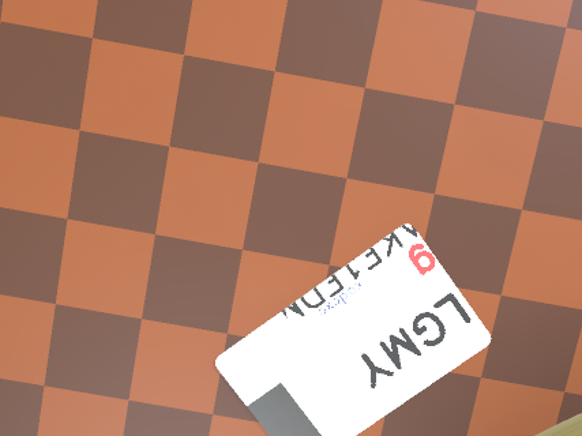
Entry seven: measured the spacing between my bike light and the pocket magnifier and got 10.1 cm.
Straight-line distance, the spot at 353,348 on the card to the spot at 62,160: 12.2 cm.
